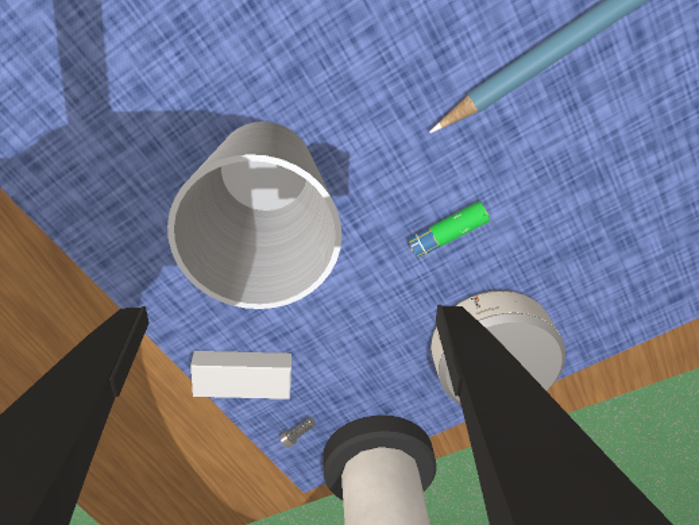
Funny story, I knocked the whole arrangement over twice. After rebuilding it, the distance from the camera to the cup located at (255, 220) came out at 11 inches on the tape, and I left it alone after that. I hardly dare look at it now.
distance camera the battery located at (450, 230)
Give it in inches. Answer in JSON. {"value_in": 11.5}
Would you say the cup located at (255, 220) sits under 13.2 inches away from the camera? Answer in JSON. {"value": true}
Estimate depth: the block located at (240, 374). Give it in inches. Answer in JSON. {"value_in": 12.8}
